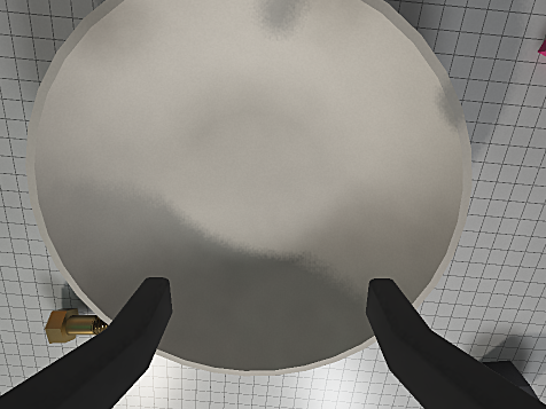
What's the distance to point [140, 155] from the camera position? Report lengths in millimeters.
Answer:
about 147 mm
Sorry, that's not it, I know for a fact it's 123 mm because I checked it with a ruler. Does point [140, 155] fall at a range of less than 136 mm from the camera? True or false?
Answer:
true
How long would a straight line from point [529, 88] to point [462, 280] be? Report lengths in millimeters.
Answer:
about 77 mm
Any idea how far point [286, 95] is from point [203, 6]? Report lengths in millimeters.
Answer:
about 37 mm
